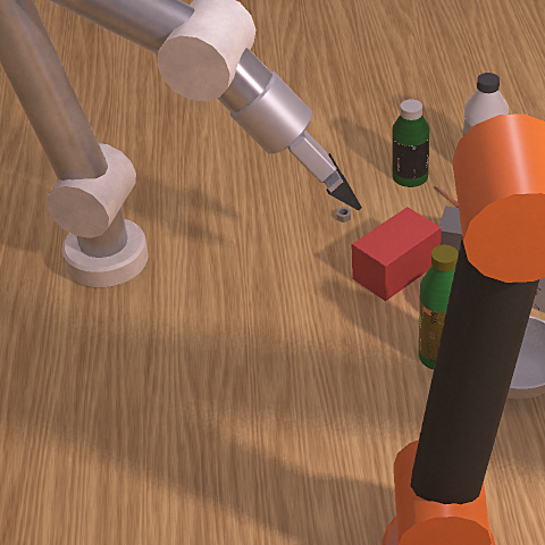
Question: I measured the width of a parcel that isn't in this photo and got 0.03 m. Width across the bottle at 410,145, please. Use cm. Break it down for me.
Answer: Distance from the camera ~ 166.7 cm
Edge pixels: (393, 143), (428, 143)
Size in pixels = 428 - 393 = 35 px
Focal length ~ 1220 px
Real size = distance from the camera * size in pixels / focal length = 166.7 * 35 / 1220 = 4.8 cm
